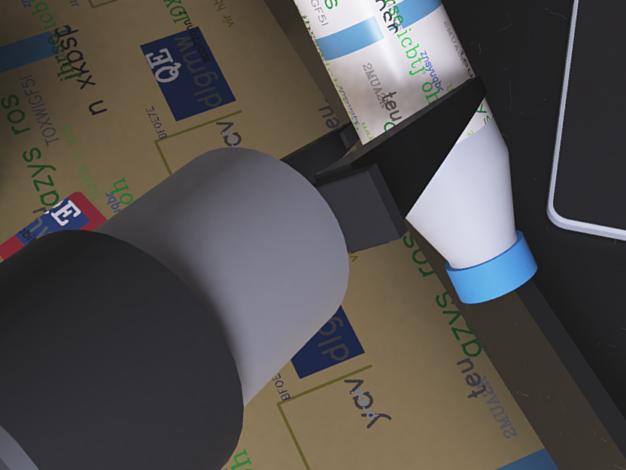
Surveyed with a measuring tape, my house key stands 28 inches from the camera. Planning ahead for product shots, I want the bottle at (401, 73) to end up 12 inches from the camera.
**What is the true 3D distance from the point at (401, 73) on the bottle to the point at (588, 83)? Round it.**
13 inches

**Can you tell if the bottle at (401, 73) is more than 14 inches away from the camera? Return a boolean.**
True

